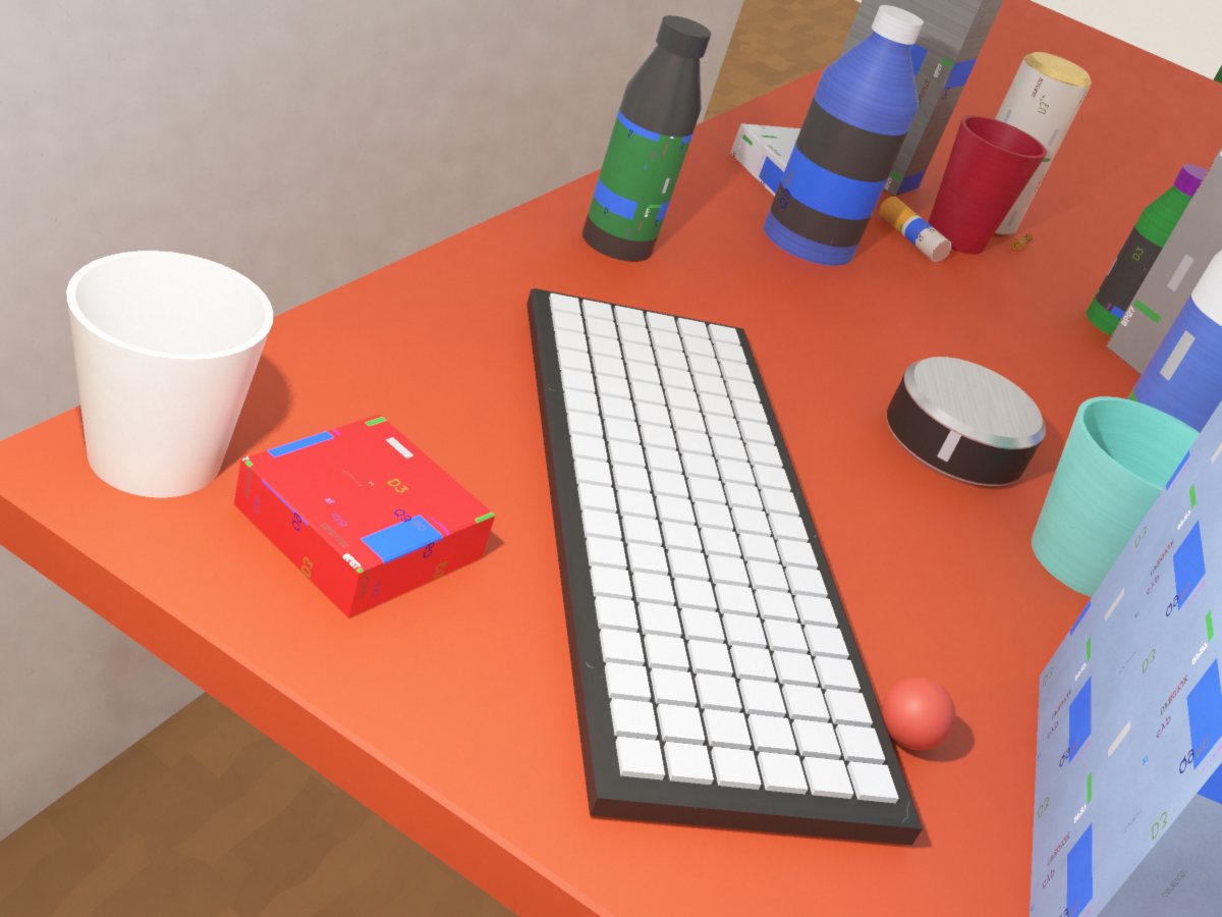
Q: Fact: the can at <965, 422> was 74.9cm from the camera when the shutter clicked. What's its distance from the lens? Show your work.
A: Distance ≈ 74.9 cm (from the question)
No estimate is needed, so the answer is 74.9 cm.
